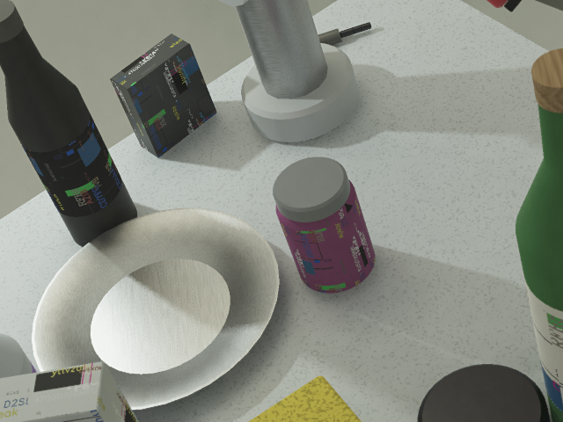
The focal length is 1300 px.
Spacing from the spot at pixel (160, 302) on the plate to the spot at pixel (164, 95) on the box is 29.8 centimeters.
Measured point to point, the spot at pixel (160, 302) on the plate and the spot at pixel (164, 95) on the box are 29.8 centimeters apart.
